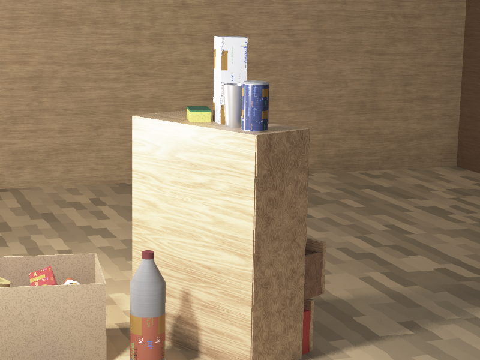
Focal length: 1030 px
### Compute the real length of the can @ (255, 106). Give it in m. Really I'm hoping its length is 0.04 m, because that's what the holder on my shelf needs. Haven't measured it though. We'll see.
around 0.13 m

